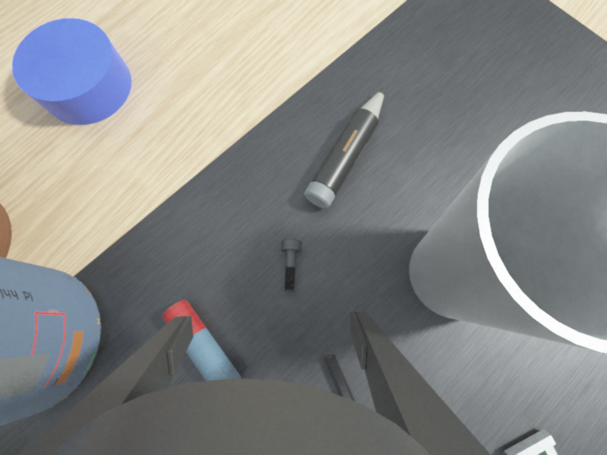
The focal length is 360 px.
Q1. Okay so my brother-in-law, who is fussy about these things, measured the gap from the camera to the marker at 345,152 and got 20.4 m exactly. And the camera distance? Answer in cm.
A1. I think there's been a mix-up: it looks like 20.4 centimeters, not 20.4 m.

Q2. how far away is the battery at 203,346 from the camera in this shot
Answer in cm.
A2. 17.9 centimeters

